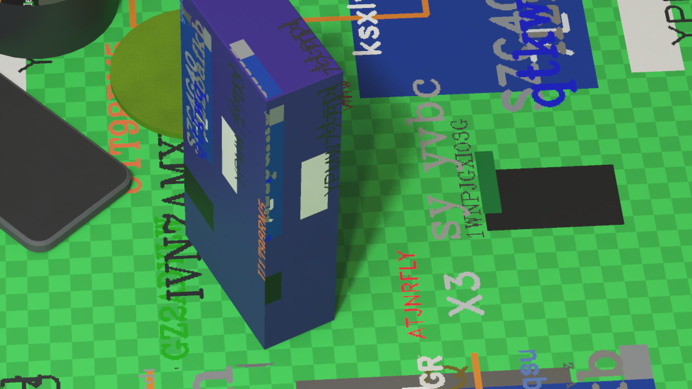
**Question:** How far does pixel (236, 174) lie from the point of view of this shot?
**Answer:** 1.3 metres

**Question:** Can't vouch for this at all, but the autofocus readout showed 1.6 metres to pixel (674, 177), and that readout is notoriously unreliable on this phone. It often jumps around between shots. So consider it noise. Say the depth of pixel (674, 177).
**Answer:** 1.5 metres

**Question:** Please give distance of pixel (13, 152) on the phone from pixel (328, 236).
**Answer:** 0.2 metres

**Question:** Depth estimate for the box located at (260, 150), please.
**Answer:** 1.3 metres

